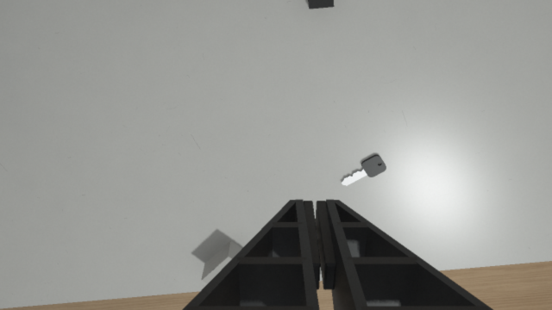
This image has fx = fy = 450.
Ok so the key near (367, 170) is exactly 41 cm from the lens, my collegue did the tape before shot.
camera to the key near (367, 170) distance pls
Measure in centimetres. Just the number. 41
